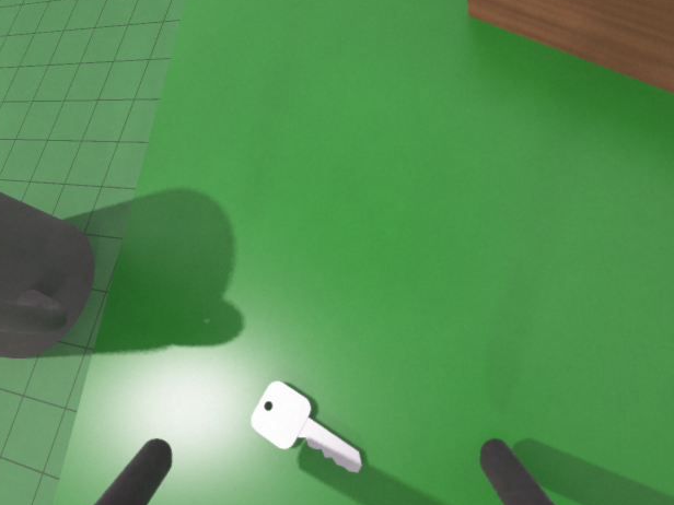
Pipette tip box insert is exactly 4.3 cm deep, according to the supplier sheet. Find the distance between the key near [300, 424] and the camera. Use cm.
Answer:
I'd say 16.5 cm.
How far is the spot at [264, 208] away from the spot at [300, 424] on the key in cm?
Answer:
Around 9.3 cm.
